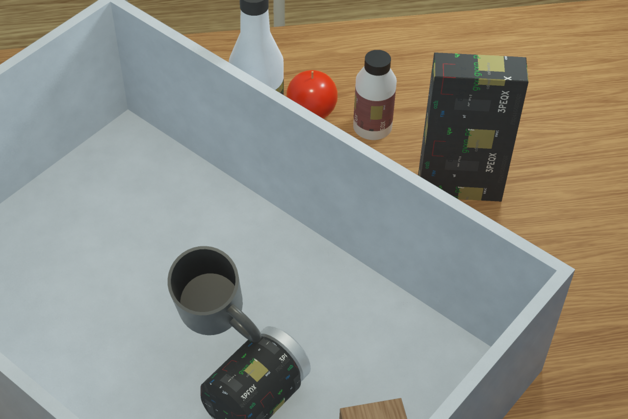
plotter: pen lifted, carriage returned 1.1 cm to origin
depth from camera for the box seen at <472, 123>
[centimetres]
Approx. 115.4 cm
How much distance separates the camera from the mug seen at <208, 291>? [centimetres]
Approx. 108.4 cm
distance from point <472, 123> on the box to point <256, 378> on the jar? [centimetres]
Approx. 36.2 cm
